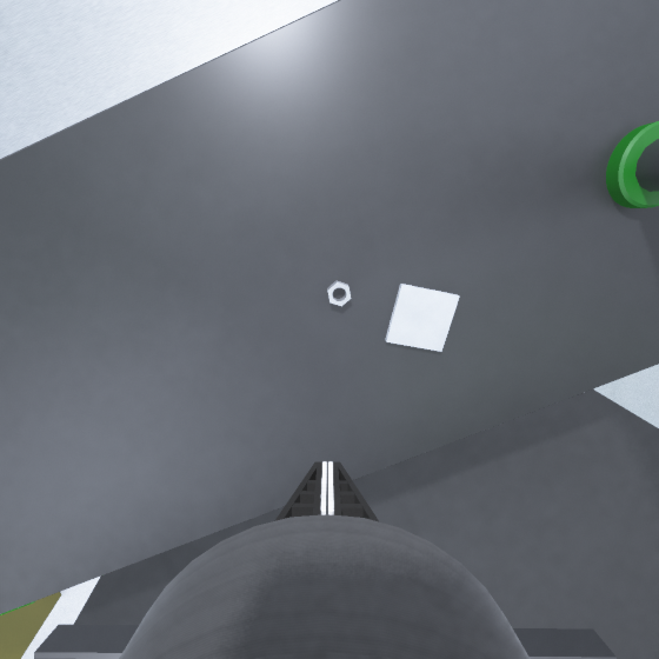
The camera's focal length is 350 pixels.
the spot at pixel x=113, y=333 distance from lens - 16.6 inches
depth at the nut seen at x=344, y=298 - 16.4 inches
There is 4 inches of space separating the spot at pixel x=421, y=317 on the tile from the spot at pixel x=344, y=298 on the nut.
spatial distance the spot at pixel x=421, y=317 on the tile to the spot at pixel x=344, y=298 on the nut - 4 inches
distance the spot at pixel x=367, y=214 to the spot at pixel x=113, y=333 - 13.3 inches
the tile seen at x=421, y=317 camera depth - 17.1 inches
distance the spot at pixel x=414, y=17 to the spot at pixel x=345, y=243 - 8.9 inches
